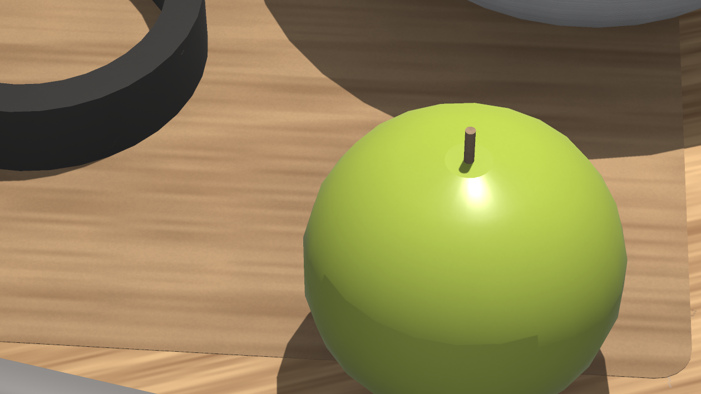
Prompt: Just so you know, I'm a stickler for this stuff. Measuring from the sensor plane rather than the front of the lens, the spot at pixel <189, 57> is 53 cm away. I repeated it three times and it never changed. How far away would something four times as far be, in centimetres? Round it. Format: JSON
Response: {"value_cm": 212}

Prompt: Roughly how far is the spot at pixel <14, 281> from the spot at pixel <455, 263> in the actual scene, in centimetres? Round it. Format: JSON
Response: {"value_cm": 12}

